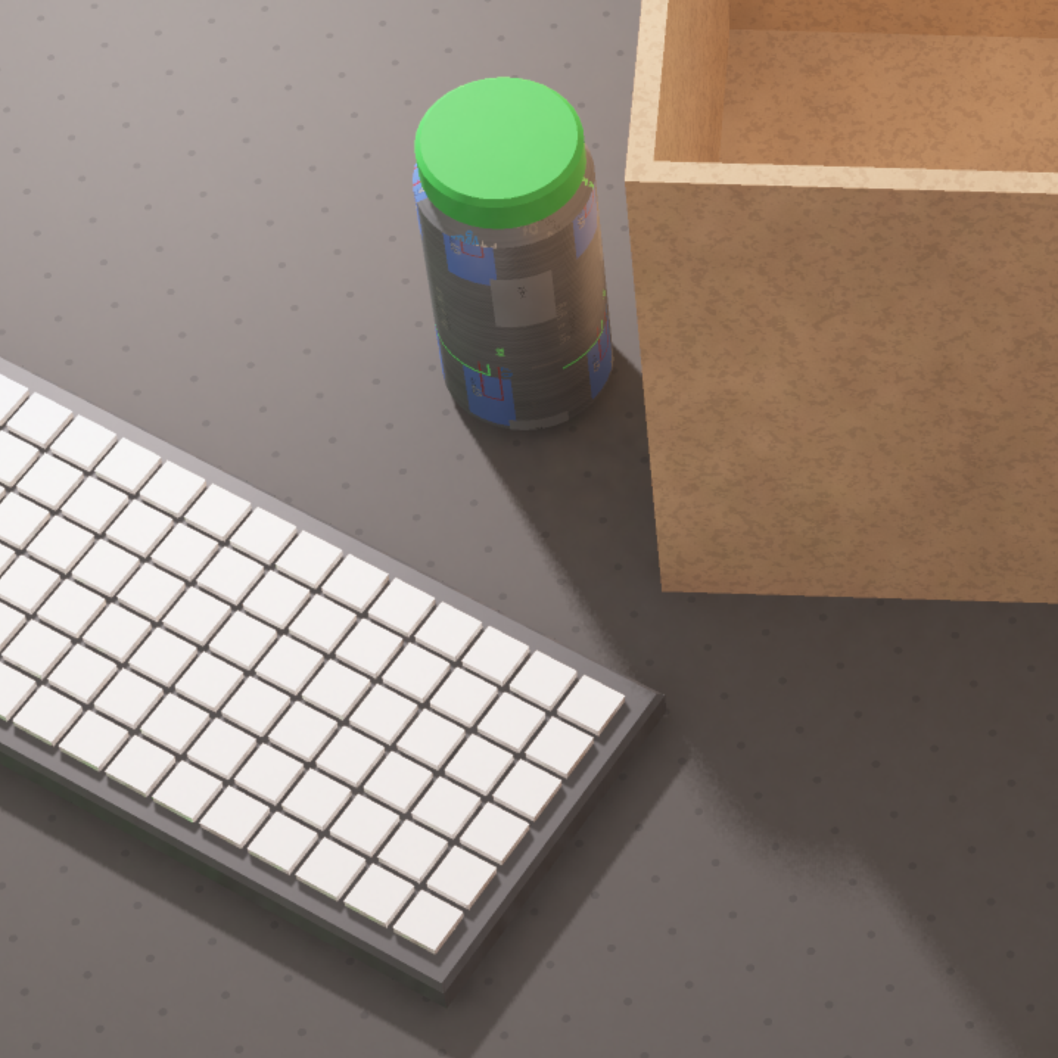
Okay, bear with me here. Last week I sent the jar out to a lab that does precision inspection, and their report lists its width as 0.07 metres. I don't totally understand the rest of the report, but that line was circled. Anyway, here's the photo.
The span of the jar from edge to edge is 0.07 metres.
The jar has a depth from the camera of 1.59 metres.
